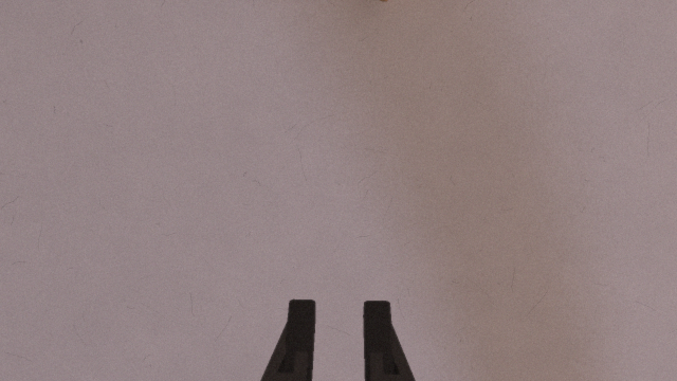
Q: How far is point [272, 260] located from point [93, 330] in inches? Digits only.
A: 4.8
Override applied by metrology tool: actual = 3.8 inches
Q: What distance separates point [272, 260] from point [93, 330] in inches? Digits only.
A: 3.8
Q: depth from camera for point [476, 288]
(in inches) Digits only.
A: 10.5
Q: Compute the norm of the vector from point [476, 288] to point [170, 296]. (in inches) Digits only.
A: 6
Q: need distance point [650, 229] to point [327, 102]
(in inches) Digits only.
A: 6.8
